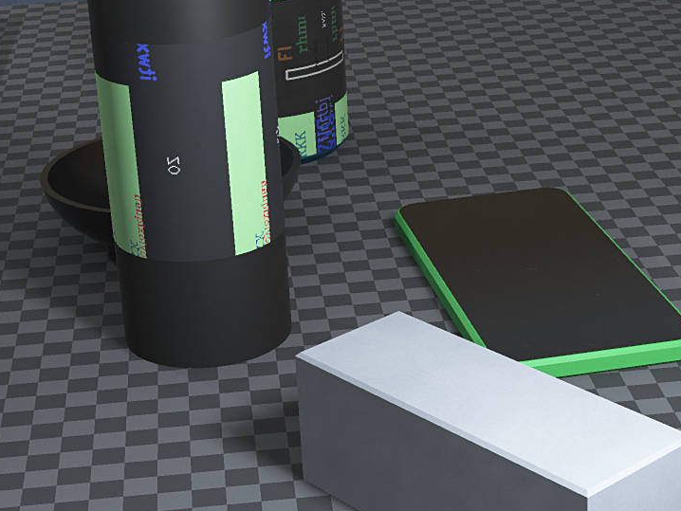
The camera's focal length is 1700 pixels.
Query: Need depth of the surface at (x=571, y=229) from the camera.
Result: 66 centimeters
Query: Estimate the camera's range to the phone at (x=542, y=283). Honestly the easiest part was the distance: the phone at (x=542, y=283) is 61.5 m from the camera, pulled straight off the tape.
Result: About 61.5 centimeters, going by the photo. Is 61.5 m a typo?
